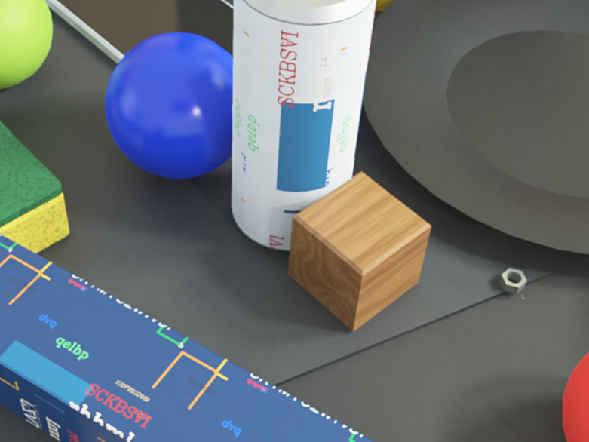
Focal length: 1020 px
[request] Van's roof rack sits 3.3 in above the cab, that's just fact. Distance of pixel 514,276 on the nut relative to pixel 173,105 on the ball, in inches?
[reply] 7
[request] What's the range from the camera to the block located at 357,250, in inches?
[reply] 16
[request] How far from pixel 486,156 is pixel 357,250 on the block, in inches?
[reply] 5
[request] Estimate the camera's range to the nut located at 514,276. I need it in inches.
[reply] 18
